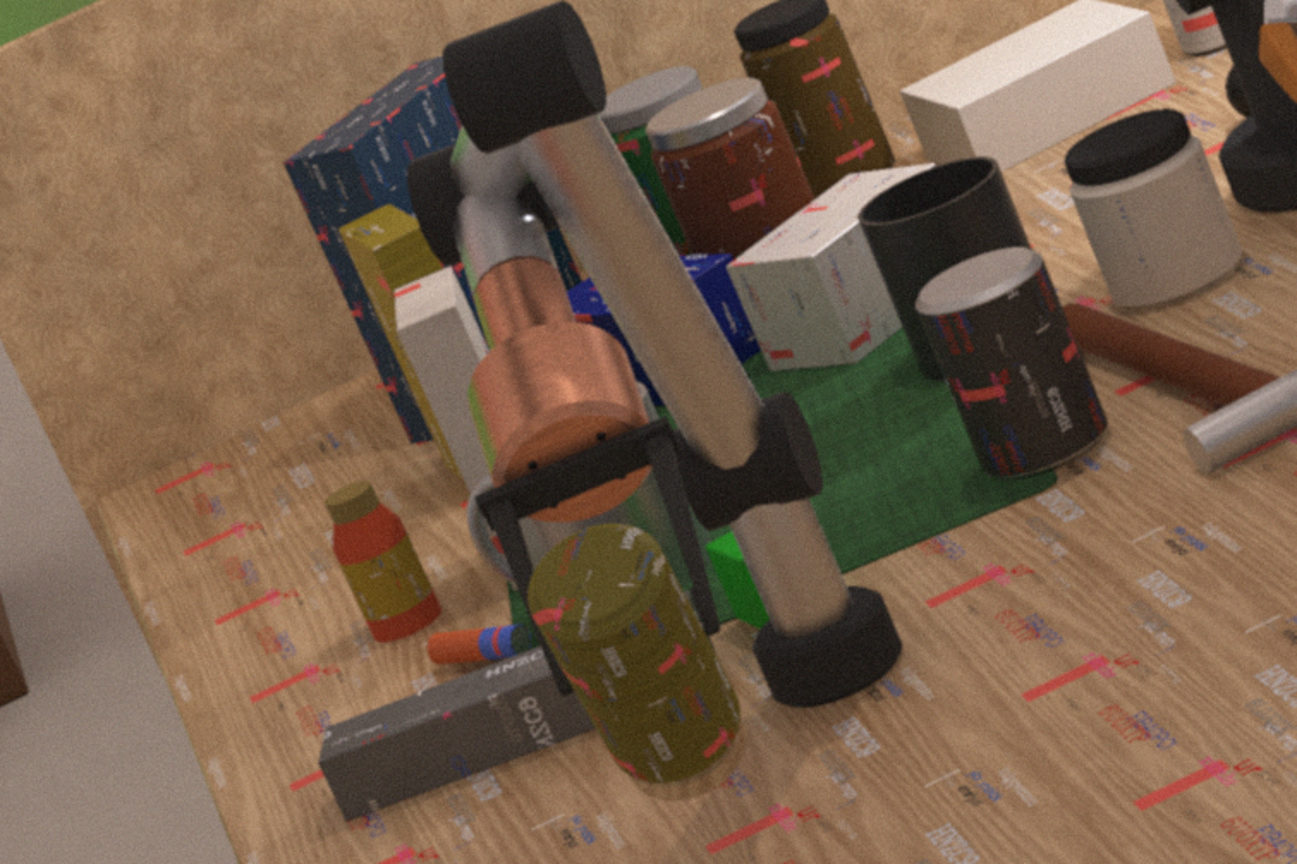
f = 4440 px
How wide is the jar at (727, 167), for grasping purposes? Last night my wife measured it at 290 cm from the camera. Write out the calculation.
Distance from the camera ~ 290.0 cm, as given
Edges: (667, 195), (790, 143)
Apparent size = sqrt((790 - 667)**2 + (195 - 143)**2) = 134 px
Physical size = distance from the camera * apparent size / focal length = 290.0 * 134 / 4440 = 8.8 cm
